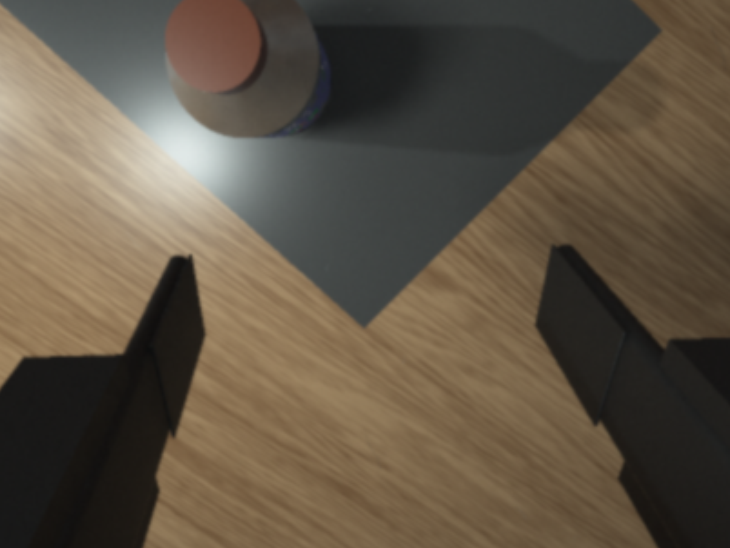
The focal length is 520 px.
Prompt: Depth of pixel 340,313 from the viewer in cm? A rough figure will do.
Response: 31

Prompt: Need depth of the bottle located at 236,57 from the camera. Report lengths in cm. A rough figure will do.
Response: 15

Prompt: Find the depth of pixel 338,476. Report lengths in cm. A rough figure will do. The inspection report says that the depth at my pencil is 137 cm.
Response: 34

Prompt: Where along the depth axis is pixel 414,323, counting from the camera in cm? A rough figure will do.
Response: 31

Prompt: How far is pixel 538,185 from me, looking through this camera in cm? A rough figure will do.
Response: 29

